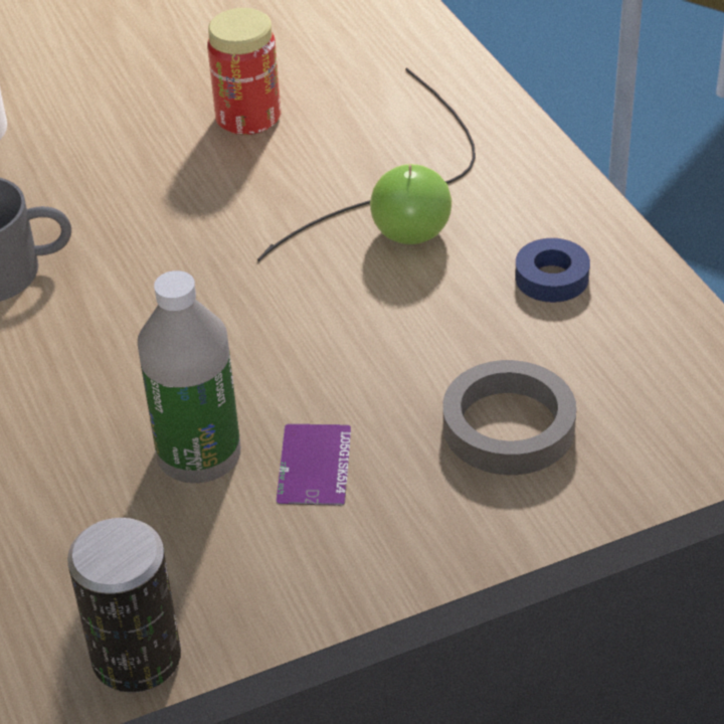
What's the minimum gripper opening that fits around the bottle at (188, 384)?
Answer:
0.07 m
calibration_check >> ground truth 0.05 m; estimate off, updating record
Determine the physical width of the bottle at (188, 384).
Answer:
0.05 m
